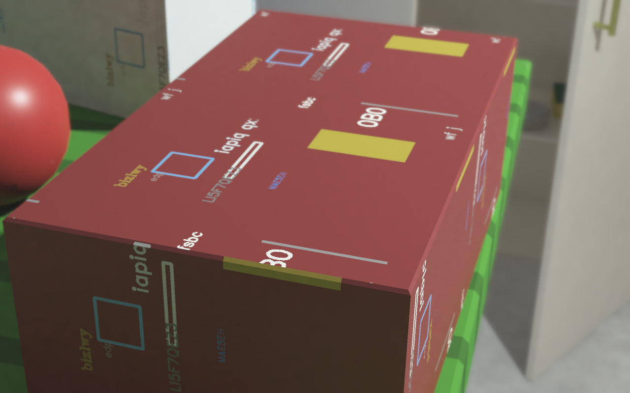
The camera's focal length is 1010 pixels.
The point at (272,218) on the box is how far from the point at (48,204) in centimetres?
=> 5.5 cm
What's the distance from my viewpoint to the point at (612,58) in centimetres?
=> 158.2 cm
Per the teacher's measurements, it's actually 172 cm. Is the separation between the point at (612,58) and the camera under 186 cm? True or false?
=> true
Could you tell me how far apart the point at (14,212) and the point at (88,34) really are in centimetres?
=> 23.3 cm
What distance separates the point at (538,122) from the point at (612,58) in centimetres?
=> 49.4 cm
